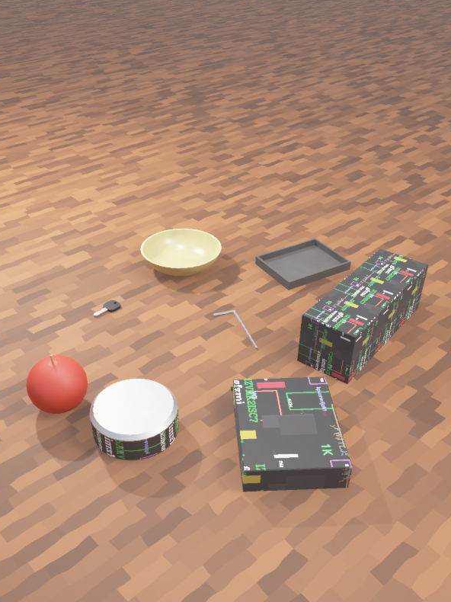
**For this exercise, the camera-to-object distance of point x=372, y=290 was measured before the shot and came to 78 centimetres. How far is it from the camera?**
78 centimetres

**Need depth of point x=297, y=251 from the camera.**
100.7 centimetres

